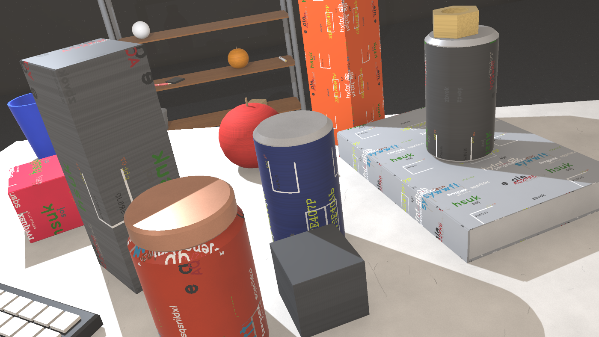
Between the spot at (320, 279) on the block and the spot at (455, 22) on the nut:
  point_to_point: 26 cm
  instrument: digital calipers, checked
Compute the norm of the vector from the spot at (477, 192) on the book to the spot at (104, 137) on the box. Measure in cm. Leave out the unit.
32
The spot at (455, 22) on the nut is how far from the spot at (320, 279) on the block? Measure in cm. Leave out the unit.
26
